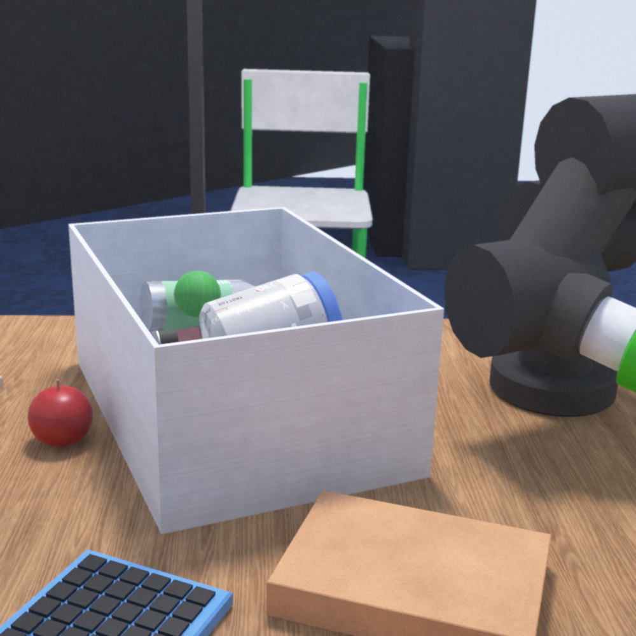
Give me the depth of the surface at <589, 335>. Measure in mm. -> It's roughly 852 mm from the lens.
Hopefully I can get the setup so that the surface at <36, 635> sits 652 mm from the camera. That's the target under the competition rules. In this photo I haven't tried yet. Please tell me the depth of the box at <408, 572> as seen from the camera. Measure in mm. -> 695 mm, roughly.
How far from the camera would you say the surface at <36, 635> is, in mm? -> It's about 642 mm away.
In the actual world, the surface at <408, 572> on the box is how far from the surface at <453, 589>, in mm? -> I get 36 mm.
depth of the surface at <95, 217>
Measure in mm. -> It's 4530 mm away.
